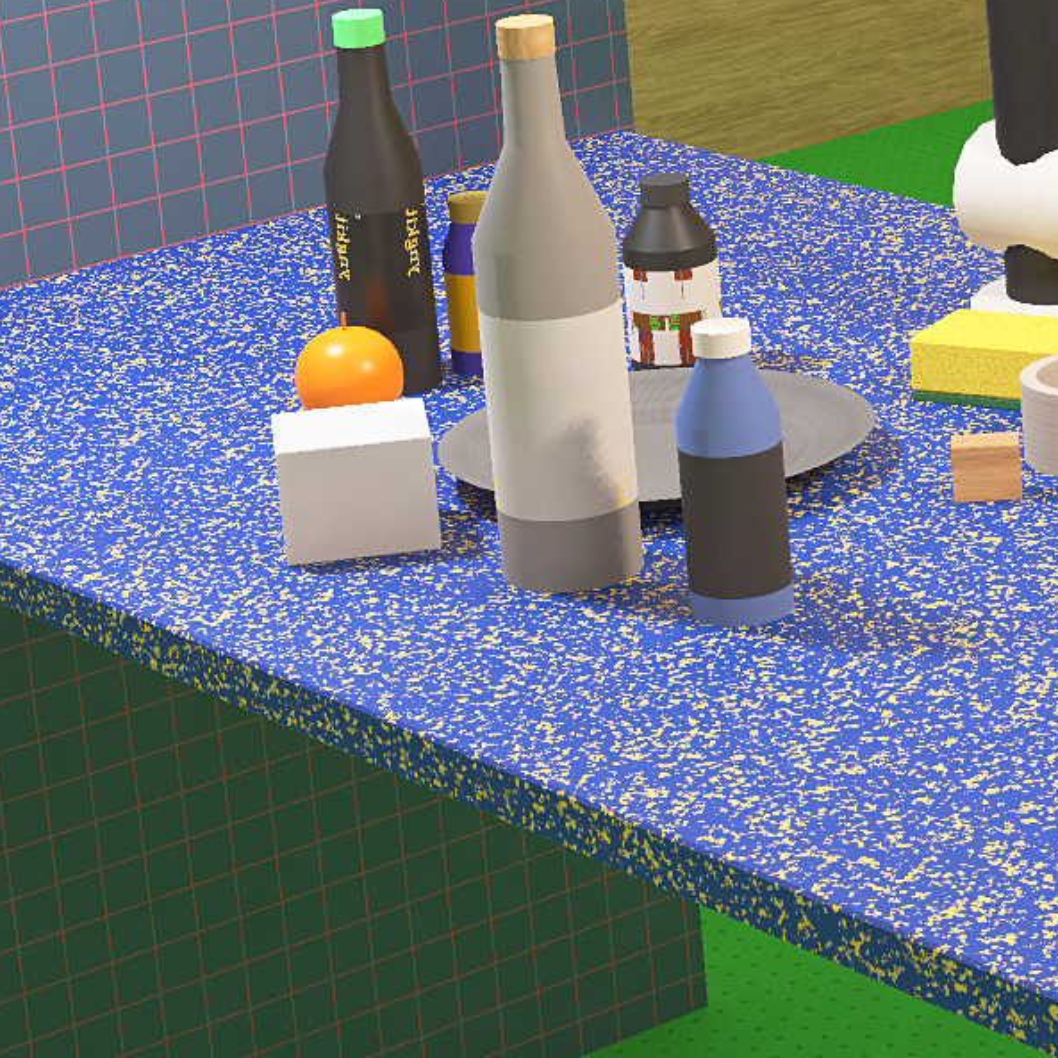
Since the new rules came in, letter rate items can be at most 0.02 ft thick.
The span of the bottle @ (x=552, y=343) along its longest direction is 1 ft.
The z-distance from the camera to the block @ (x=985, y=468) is 8.7 ft.
